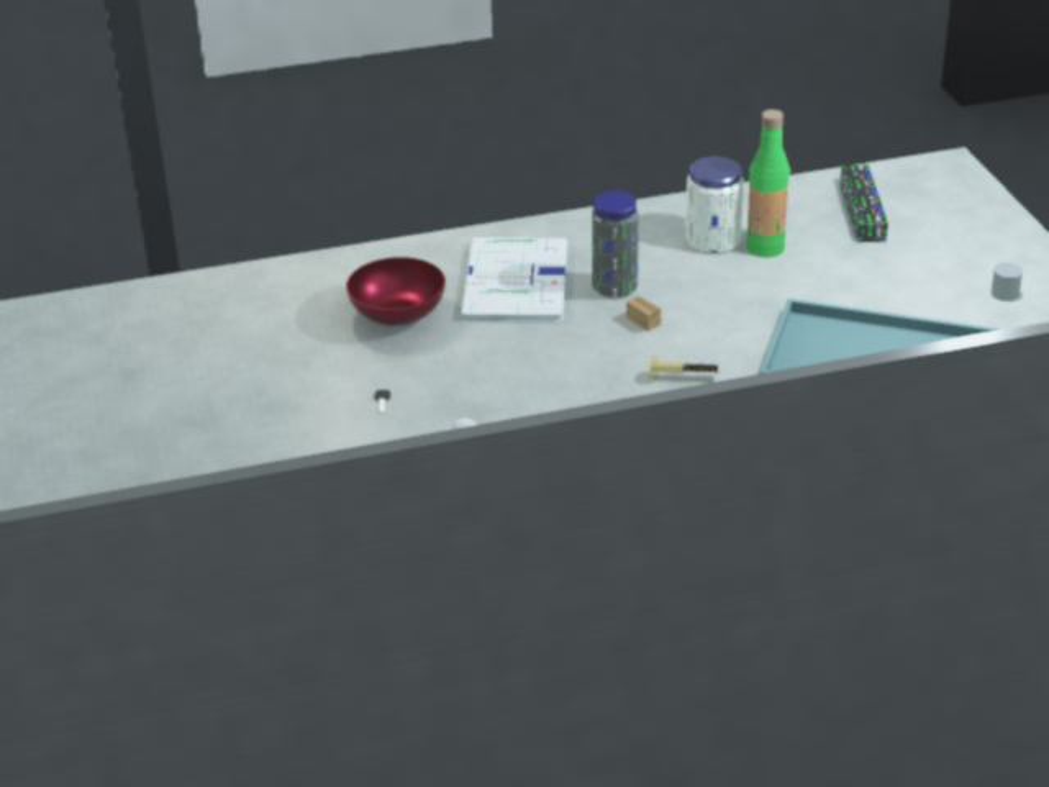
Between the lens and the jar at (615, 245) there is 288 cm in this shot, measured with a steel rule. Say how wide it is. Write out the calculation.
Distance from the camera ≈ 288.0 cm (from the question)
Edge pixels: (592, 245), (638, 245)
Span in the image = 638 − 592 = 46 px
Focal length ≈ 1910 px
Actual span = distance from the camera × span in the image / focal length = 288.0 × 46 / 1910 = 6.9 cm
